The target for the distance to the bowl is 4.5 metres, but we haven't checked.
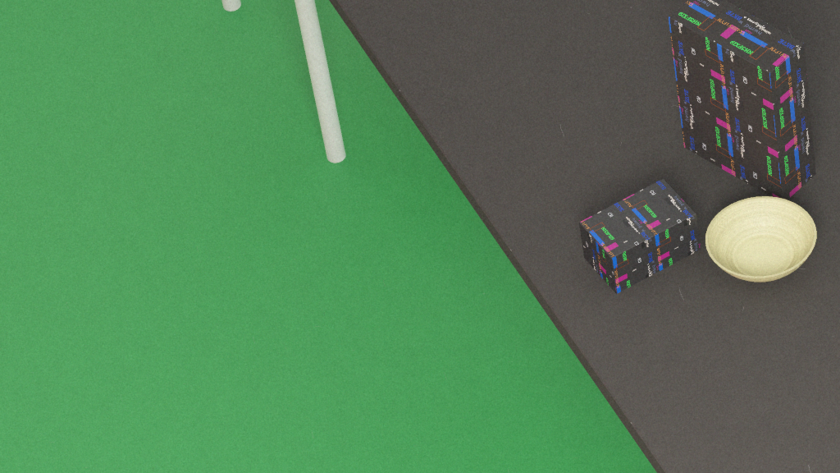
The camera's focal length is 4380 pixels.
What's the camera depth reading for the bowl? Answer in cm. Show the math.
Physical size: about 12.9 cm
Edges: (705, 239), (815, 239)
Apparent size = 815 - 705 = 110 px
Distance = focal length * physical size / apparent size = 4380 * 12.9 / 110 = 513.7 cm
